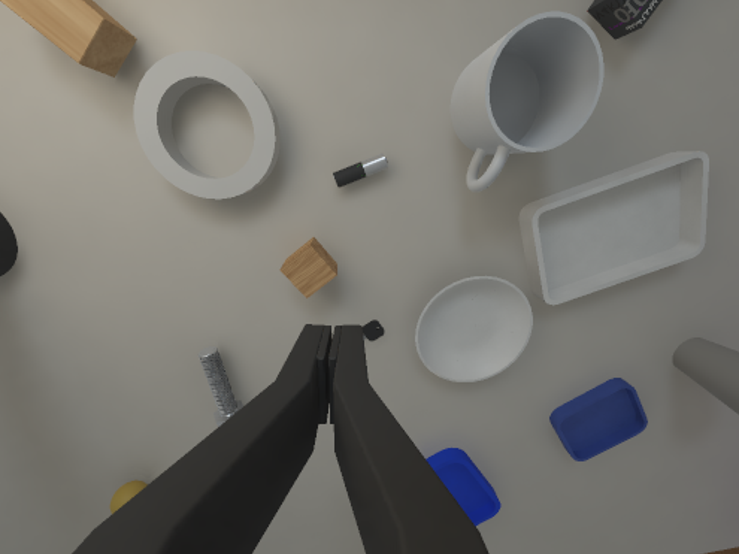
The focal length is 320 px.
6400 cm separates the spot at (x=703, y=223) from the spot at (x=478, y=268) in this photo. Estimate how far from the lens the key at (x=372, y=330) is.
That's 36 cm.

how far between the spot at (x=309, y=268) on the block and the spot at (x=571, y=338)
Roughly 32.9 cm.

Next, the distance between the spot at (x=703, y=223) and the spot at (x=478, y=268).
Roughly 22.9 cm. The 6400 cm figure must have the wrong number or unit.

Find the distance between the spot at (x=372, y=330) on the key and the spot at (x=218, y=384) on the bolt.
Somewhere around 17.7 cm.

